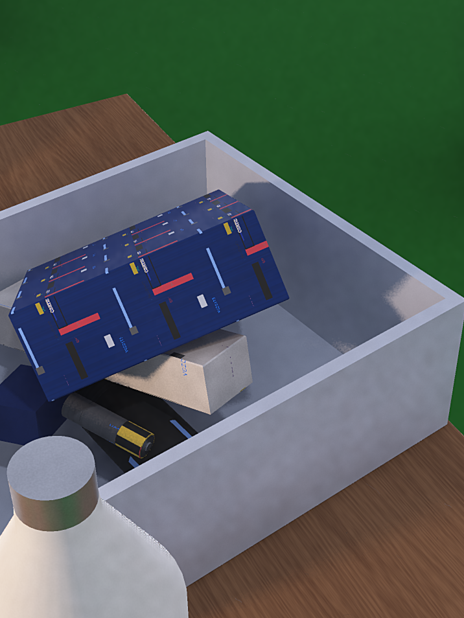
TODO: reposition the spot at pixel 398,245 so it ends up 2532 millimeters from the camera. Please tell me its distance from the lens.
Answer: 2445 millimeters
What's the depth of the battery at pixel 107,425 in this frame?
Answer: 719 millimeters
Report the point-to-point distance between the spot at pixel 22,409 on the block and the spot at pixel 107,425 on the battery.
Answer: 60 millimeters
